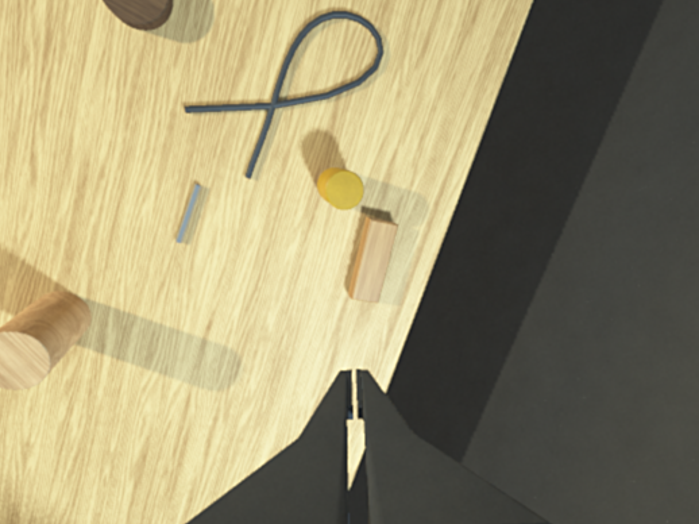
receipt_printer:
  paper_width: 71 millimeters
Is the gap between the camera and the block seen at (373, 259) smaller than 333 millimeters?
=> no
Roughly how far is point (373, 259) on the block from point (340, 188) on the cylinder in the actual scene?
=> About 89 millimeters.
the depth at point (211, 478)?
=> Maybe 470 millimeters.
